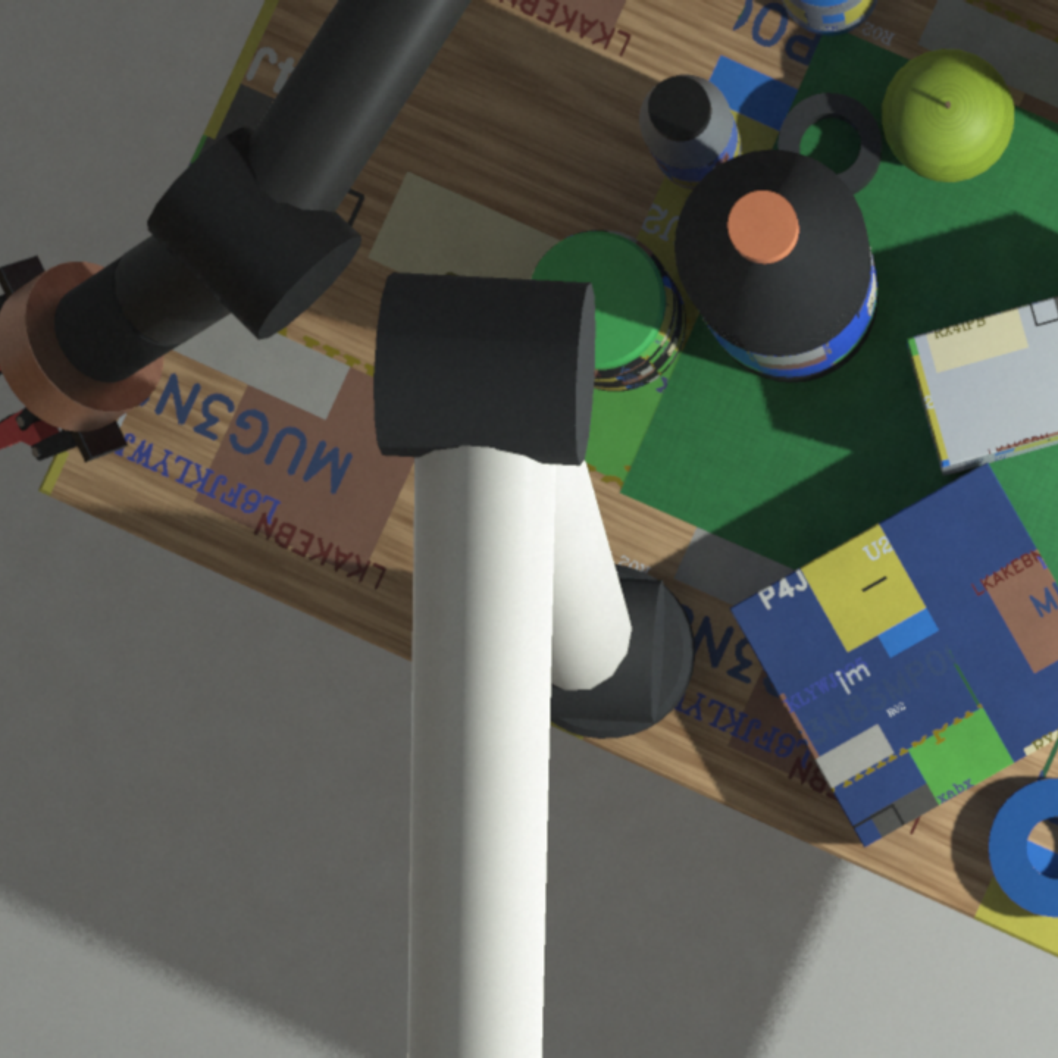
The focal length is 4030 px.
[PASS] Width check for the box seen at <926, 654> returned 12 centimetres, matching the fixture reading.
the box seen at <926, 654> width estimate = 12 centimetres
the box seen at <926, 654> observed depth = 163 centimetres
